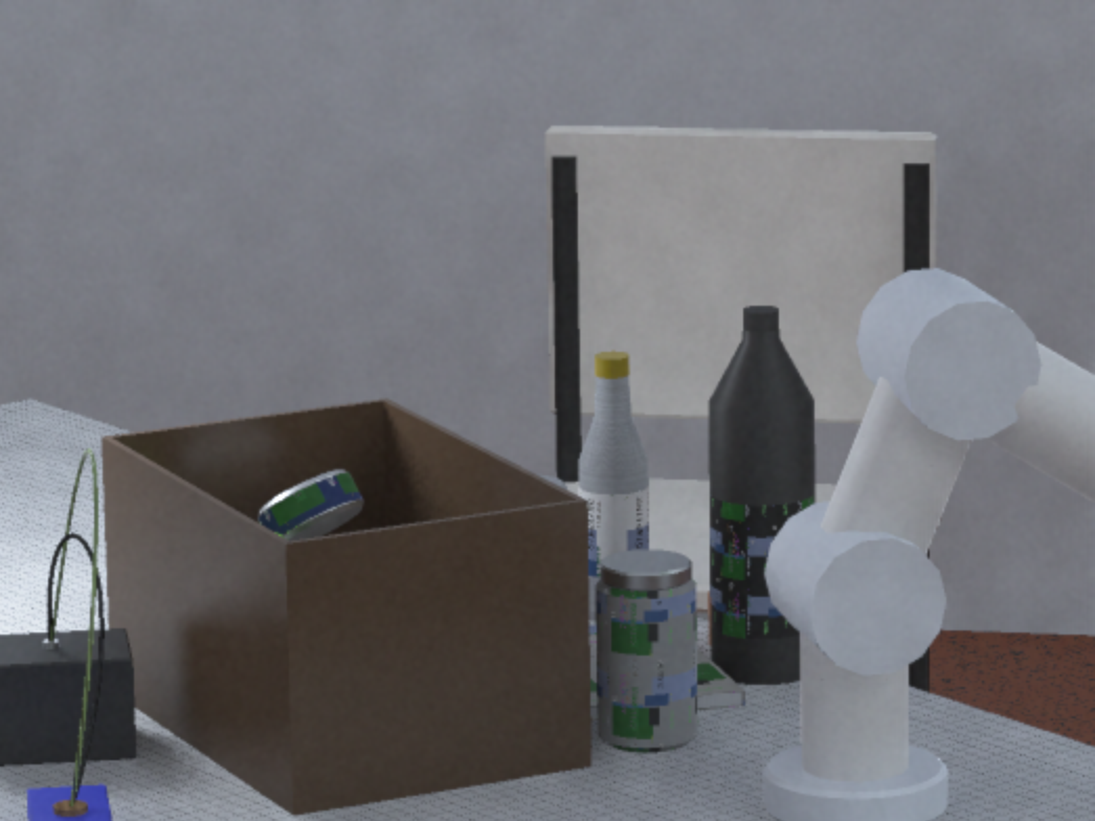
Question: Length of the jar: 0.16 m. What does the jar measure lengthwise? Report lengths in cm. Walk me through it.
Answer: Physical span ≈ 16.0 cm (from the question)
No estimate is needed, so the answer is 16.0 cm.
